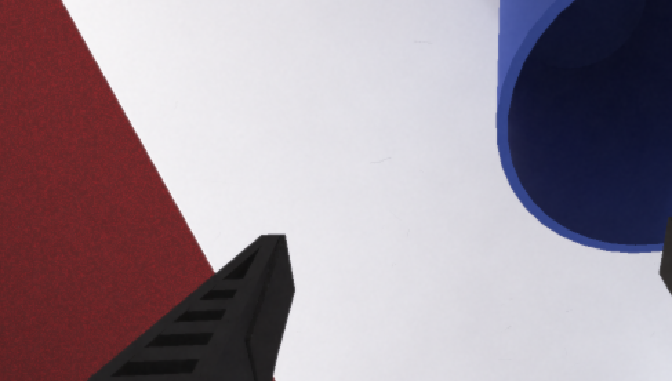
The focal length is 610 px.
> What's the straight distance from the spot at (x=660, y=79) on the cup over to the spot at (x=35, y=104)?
1344 millimeters
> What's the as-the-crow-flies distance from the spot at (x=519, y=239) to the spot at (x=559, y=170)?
123 millimeters
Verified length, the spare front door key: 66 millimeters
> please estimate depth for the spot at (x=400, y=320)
348 millimeters
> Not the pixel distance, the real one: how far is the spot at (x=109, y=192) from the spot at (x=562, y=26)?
1337 millimeters
